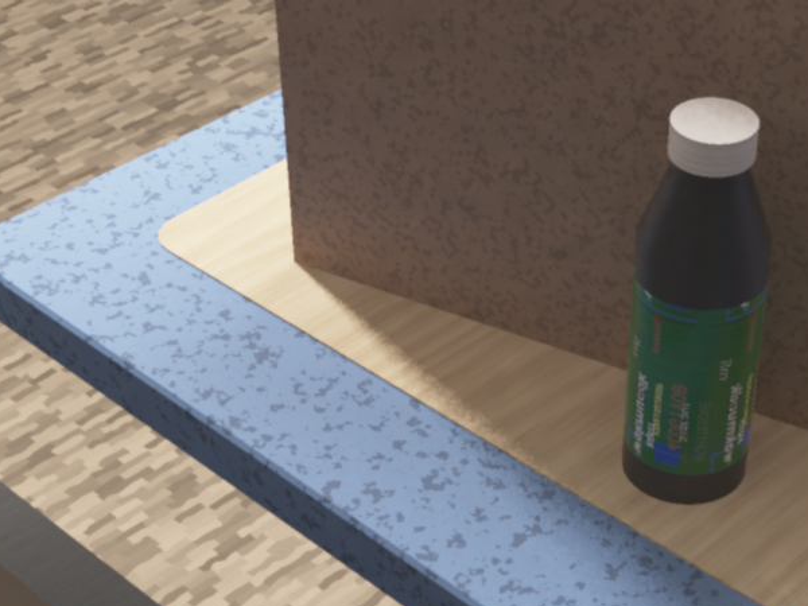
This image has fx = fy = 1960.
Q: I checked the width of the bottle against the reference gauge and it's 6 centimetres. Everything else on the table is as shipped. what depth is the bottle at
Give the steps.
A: Real size = 6.0 cm (given)
Edges: (632, 296), (764, 306)
Size in the image = sqrt((764 - 632)**2 + (306 - 296)**2) = 132 px
Depth = focal length * real size / size in the image = 1960 * 6.0 / 132 = 89.1 cm
